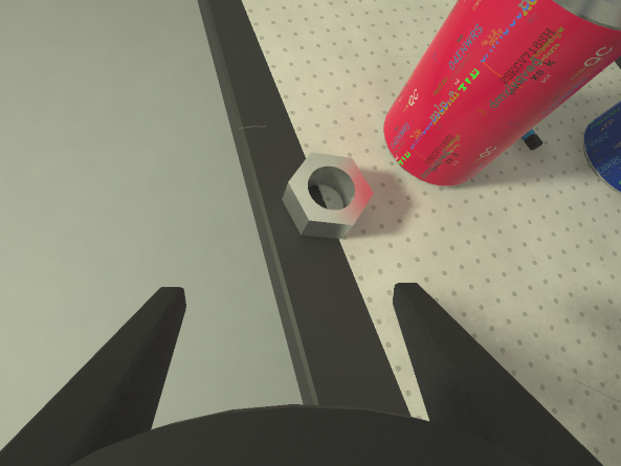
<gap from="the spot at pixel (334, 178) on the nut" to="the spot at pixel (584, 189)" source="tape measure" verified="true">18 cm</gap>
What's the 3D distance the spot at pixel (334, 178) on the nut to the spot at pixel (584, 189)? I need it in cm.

18 cm

